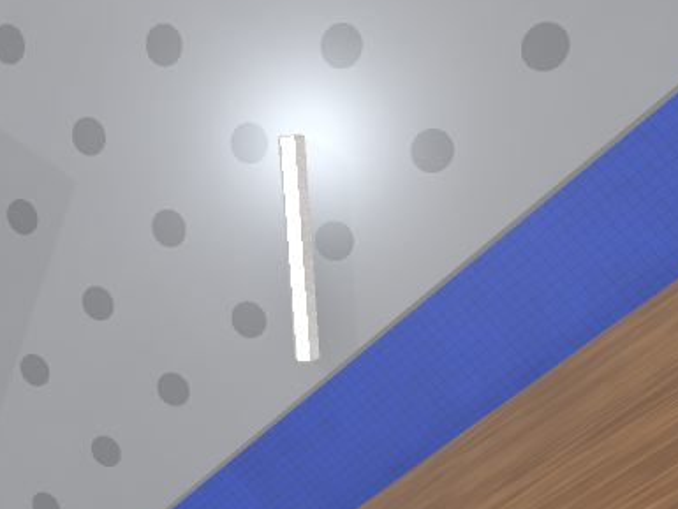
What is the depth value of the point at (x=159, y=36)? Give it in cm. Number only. 23.2
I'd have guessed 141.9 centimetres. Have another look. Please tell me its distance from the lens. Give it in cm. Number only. 23.2
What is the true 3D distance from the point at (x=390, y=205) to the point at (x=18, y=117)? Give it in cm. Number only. 14.6
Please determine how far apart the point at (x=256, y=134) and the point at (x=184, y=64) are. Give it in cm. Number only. 3.5
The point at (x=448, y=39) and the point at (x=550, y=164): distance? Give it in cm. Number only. 5
